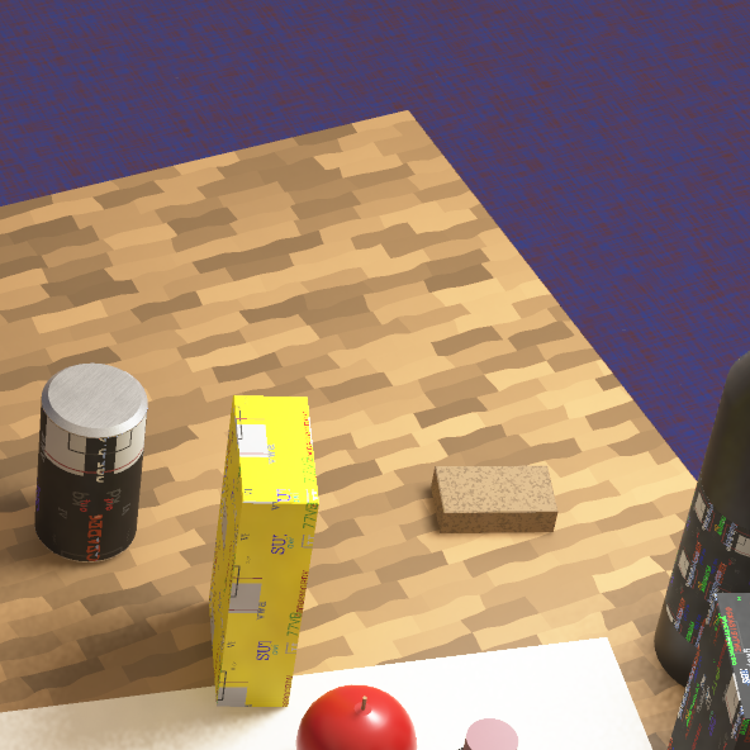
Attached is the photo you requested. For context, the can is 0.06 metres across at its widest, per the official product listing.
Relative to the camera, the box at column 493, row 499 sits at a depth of 1.89 metres.
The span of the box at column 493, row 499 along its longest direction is 0.08 metres.
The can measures 0.06 metres across.
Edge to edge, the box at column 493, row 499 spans 0.04 metres.
